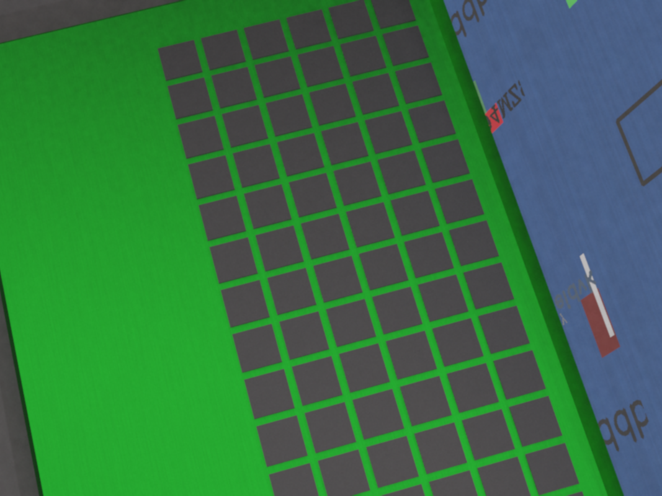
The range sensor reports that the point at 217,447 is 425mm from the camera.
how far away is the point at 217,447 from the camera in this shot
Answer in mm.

425

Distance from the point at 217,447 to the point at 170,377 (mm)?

31

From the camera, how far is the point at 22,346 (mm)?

439

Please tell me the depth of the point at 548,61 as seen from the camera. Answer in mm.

428

